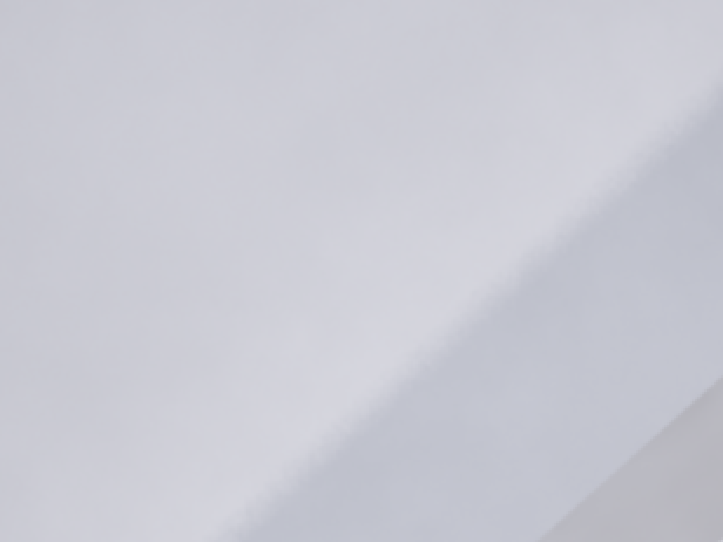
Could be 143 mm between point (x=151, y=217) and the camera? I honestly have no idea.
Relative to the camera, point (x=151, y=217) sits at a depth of 235 mm.
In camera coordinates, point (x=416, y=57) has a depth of 233 mm.
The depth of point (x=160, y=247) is 236 mm.
